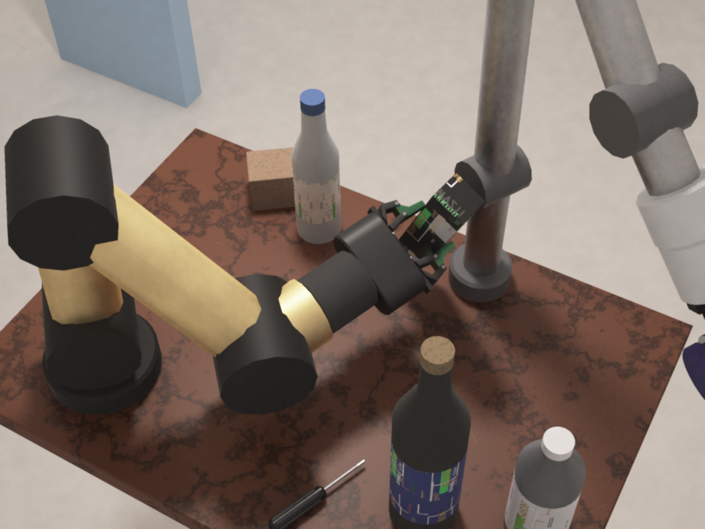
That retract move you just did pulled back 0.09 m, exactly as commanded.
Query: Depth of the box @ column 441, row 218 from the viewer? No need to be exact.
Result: 1.14 m
